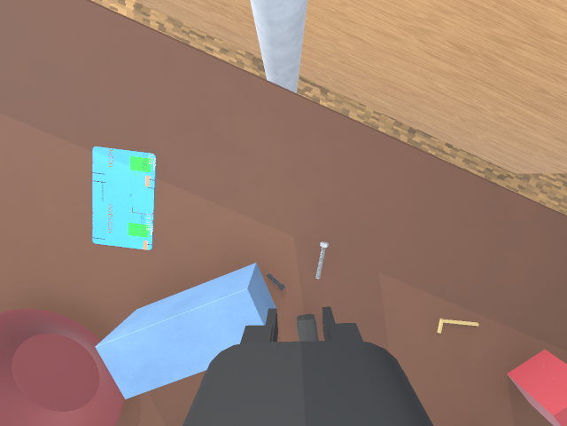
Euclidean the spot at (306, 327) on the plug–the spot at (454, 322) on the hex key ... 5.4 inches
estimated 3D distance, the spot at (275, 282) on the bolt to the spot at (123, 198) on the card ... 6 inches
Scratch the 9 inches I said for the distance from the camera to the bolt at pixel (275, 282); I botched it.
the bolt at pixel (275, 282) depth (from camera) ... 8.7 inches
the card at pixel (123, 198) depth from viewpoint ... 8.5 inches
